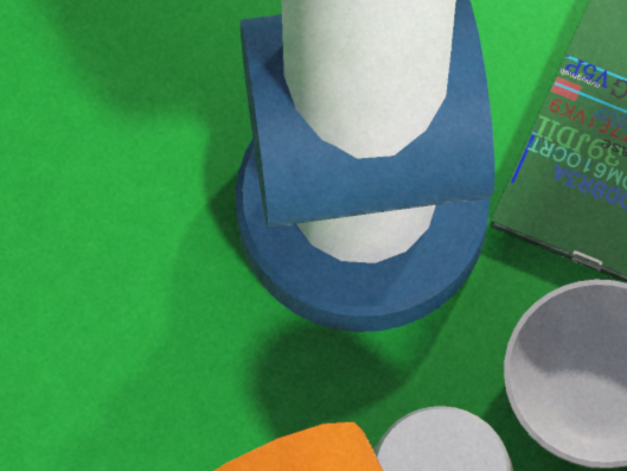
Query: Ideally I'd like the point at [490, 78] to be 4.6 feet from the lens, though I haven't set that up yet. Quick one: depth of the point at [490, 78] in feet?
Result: 5.5
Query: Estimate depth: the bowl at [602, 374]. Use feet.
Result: 5.3
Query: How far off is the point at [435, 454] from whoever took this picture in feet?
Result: 4.9
